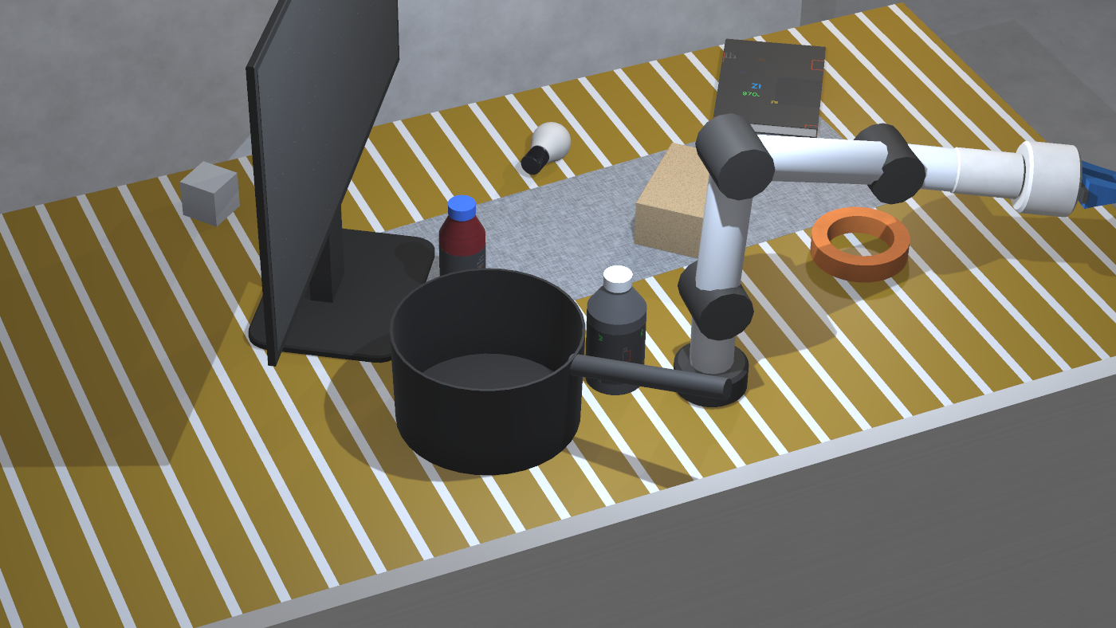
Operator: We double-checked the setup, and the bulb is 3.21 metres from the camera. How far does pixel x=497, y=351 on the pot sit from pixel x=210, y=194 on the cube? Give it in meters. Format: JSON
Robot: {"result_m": 0.43}
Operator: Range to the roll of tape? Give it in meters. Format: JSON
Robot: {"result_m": 3.05}
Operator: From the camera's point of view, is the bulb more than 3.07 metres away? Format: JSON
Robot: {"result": true}
